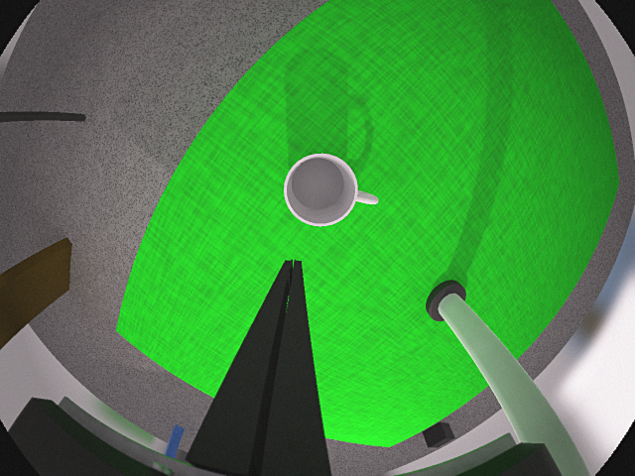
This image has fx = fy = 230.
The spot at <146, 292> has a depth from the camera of 371 mm.
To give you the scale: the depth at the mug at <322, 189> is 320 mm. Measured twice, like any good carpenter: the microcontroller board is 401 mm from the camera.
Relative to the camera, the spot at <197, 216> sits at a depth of 327 mm.
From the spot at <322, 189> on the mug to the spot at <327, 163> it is 39 mm.
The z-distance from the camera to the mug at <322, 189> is 320 mm.
